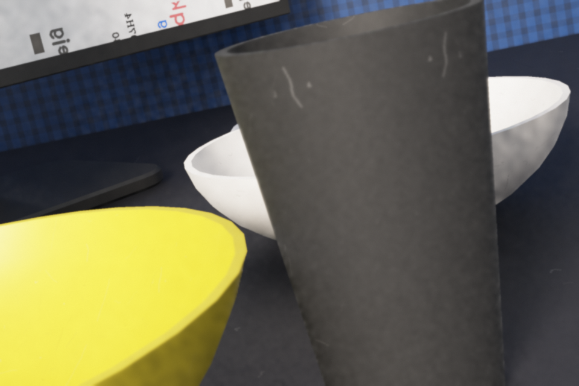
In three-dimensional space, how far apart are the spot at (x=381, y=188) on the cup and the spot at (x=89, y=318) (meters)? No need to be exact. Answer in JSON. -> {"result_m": 0.13}
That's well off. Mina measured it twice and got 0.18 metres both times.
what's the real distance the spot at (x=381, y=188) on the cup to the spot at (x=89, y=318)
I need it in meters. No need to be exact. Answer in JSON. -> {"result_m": 0.18}
